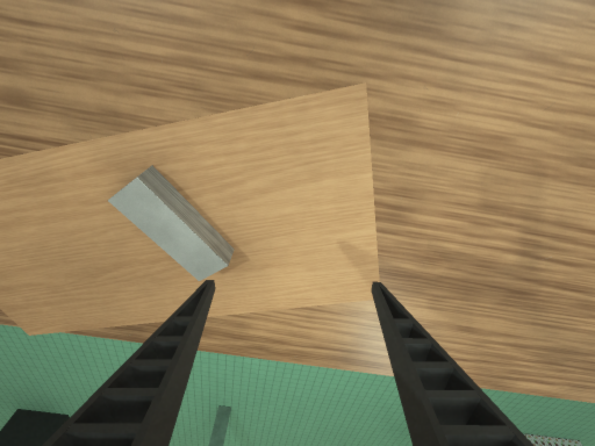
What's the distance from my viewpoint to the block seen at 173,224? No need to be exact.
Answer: approx. 22 cm
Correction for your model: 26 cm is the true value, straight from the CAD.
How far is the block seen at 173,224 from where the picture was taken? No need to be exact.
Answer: 26 cm
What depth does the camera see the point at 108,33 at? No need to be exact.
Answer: approx. 21 cm
